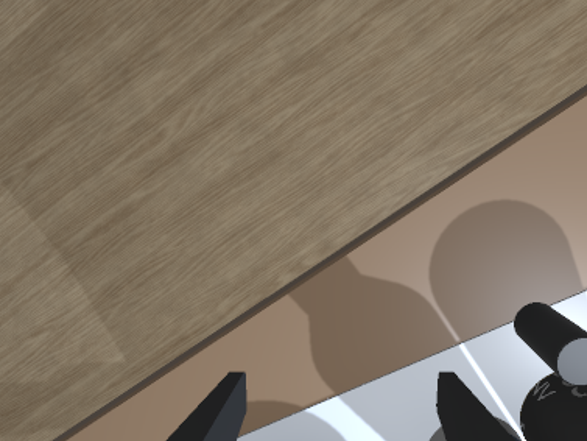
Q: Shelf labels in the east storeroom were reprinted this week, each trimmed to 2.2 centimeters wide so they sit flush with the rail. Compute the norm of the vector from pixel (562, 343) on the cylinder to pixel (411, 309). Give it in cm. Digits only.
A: 8.4
